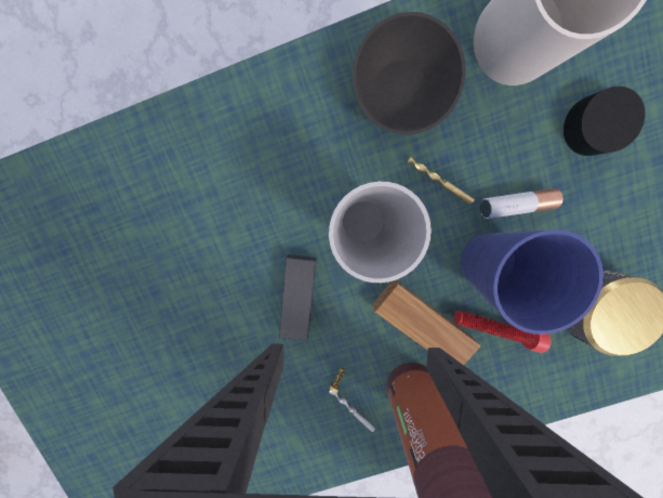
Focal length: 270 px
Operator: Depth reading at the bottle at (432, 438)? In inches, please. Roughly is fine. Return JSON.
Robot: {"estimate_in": 9}
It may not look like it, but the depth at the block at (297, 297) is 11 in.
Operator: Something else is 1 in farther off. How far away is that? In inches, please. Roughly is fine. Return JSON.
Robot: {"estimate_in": 12}
